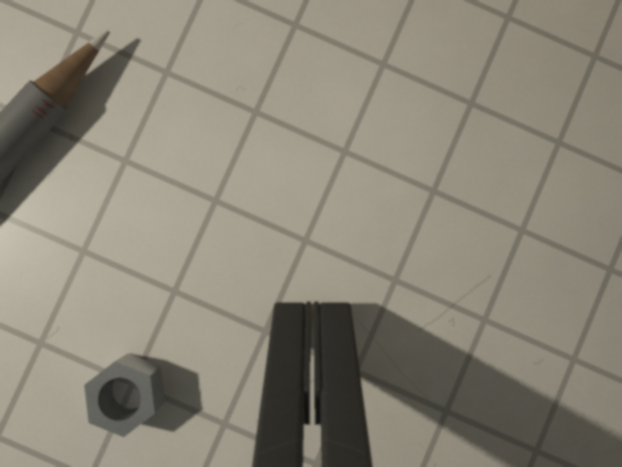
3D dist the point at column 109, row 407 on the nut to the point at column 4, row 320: 4.4 cm
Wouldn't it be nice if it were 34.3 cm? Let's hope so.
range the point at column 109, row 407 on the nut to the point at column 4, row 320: 4.4 cm
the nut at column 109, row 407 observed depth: 13.3 cm
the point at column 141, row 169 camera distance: 14.2 cm
